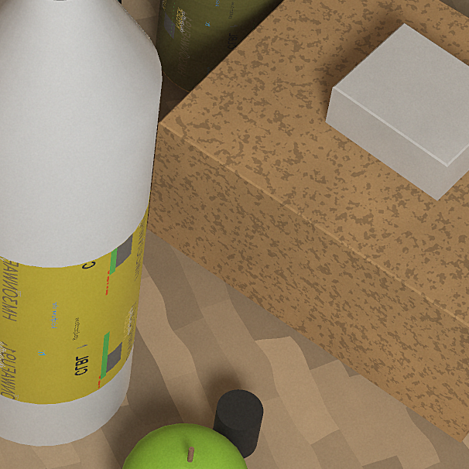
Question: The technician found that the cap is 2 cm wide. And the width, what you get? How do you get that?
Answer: Actual size: about 2.0 cm (as stated)
So the width is 2.0 cm.
